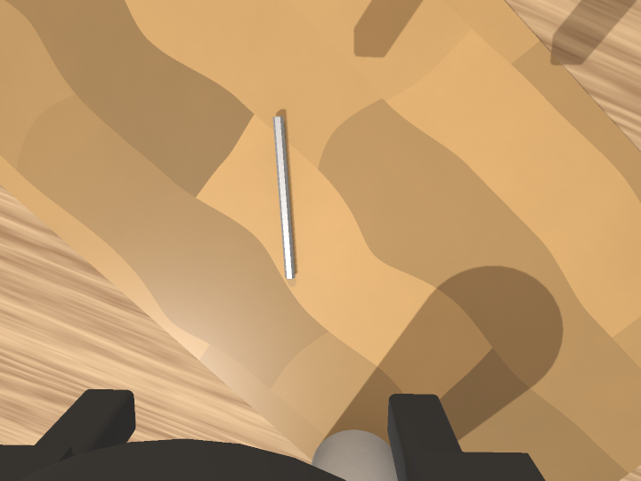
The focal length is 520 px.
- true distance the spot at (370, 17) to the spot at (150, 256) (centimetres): 16.3
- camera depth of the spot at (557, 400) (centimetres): 28.1
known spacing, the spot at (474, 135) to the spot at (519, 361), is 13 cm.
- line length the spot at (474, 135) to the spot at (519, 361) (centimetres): 13
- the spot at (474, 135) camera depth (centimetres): 26.8
